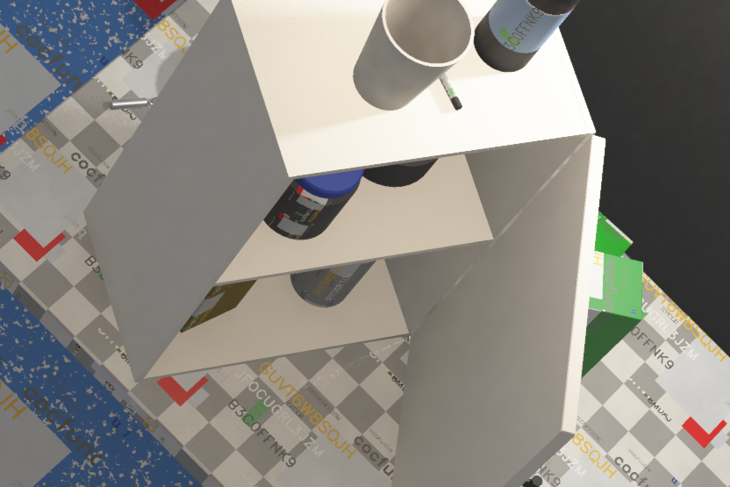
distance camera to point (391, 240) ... 3.39 m
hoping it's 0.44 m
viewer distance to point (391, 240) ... 3.39 m
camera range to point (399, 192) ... 3.41 m
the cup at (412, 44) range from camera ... 3.16 m
